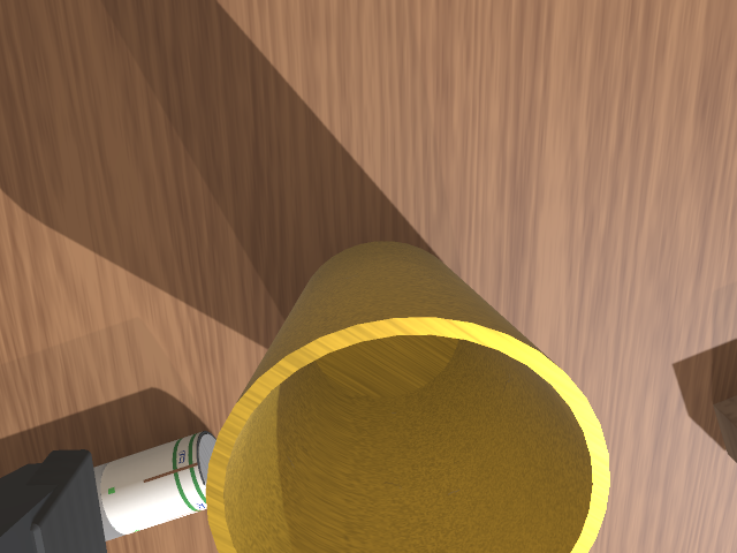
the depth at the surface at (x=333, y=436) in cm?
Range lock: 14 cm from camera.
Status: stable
14 cm
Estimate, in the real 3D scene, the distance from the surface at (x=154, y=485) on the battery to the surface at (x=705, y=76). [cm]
around 15 cm
